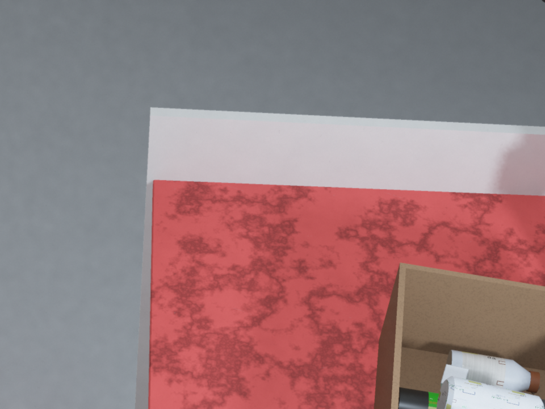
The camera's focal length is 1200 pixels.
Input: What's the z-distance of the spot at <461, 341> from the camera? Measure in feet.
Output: 5.7
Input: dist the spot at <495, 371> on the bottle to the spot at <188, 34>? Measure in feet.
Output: 6.9
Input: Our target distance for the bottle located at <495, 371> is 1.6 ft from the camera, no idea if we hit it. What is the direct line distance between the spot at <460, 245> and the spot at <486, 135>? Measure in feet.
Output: 0.6
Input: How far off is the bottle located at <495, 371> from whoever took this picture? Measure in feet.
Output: 5.6
